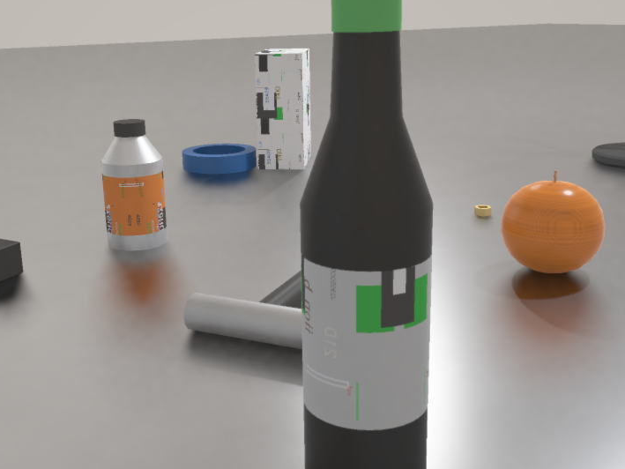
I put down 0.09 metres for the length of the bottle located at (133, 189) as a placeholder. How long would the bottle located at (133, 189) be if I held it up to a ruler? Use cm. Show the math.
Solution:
Depth ≈ 75.1 cm
Edges: (128, 119), (138, 250)
Size in pixels = sqrt((138 - 128)^2 + (250 - 119)^2) = 131 px
Focal length ≈ 790 px
True size = depth * size in pixels / focal length = 75.1 * 131 / 790 = 12.5 cm
